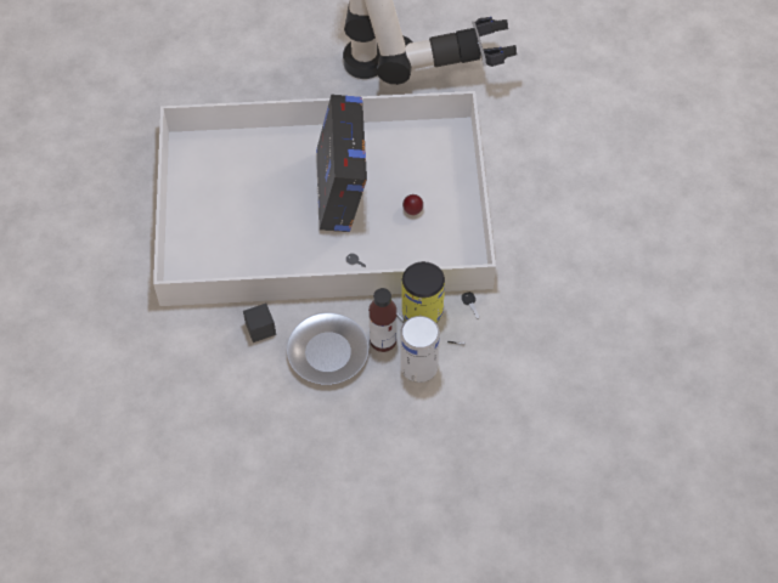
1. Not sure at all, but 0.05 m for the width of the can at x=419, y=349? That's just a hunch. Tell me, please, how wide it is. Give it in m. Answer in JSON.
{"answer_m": 0.06}
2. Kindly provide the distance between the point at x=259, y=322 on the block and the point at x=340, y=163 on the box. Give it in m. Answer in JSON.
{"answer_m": 0.31}
